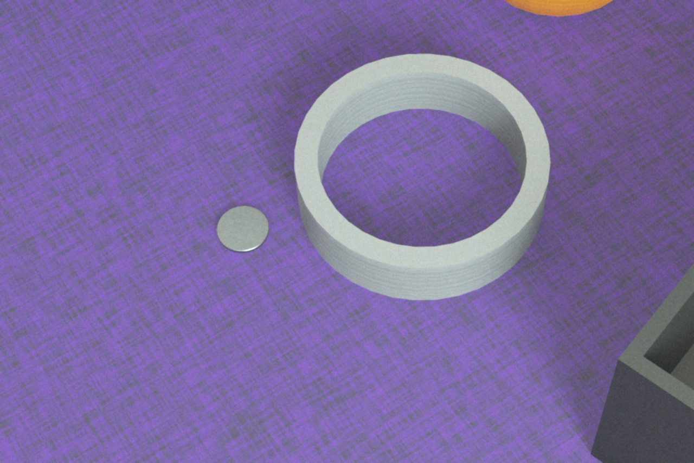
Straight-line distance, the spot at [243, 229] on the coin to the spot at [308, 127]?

4.5 cm.

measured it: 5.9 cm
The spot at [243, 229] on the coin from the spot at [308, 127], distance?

5.9 cm.

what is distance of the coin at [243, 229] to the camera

72.6 cm.

